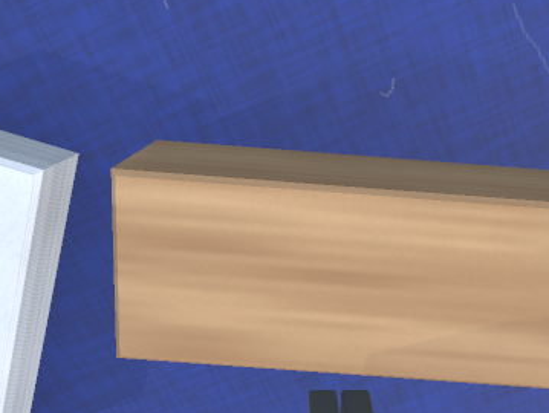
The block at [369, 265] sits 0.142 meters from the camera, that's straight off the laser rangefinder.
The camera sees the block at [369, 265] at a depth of 0.142 meters.
